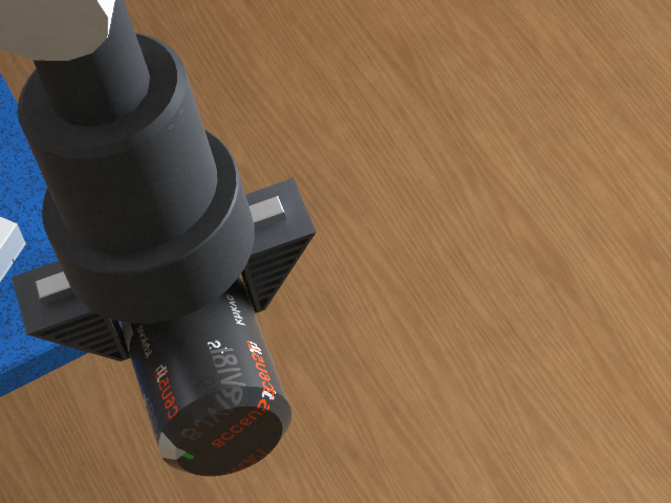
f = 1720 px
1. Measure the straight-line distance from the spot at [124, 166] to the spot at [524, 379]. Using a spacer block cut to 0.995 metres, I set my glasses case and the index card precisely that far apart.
1.292 metres
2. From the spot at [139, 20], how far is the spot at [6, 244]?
1.124 metres
